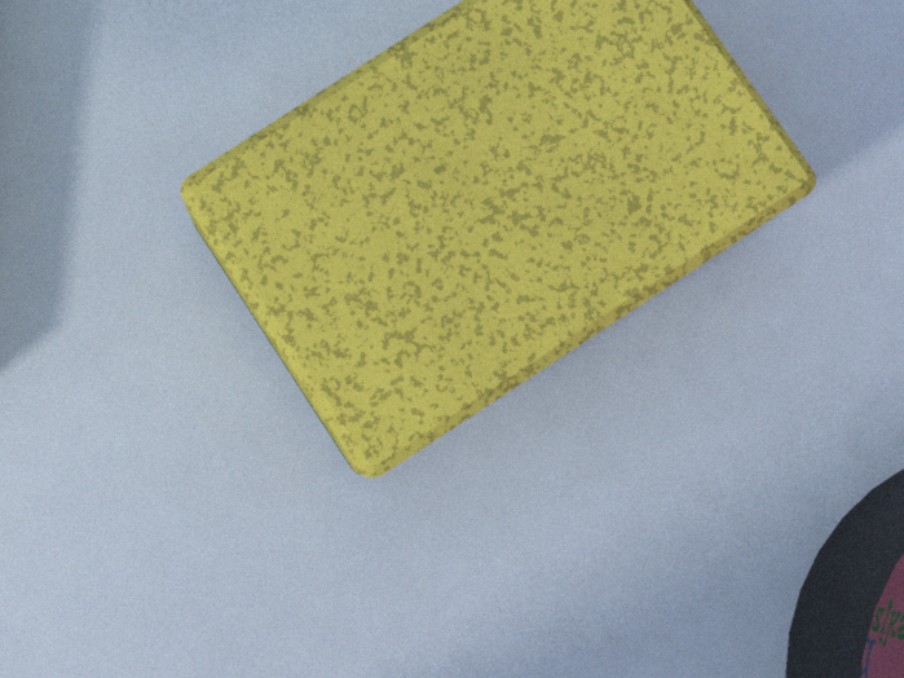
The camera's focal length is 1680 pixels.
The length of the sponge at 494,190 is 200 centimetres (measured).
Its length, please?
About 9.1 centimetres, going by the photo. Is 200 centimetres a typo?

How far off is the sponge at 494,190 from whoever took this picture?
28 centimetres

